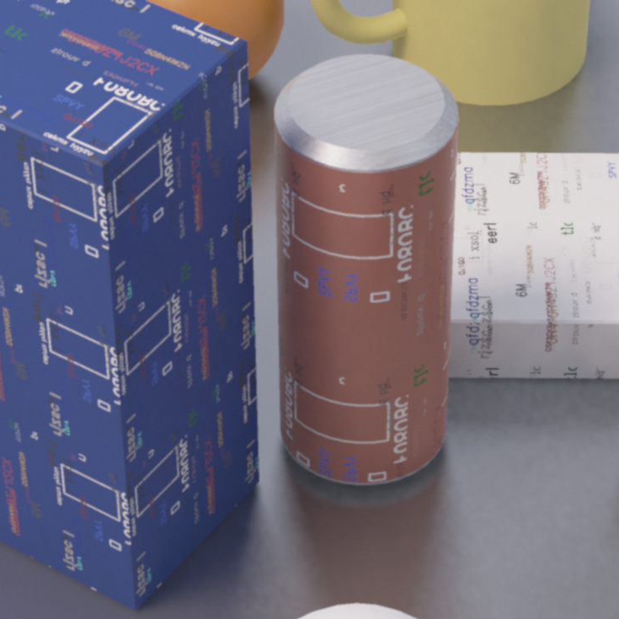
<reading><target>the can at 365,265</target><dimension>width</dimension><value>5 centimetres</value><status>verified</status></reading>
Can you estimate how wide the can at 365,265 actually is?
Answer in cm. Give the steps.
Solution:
Actual size ≈ 5.0 cm (your figure)
So the width is 5.0 cm.
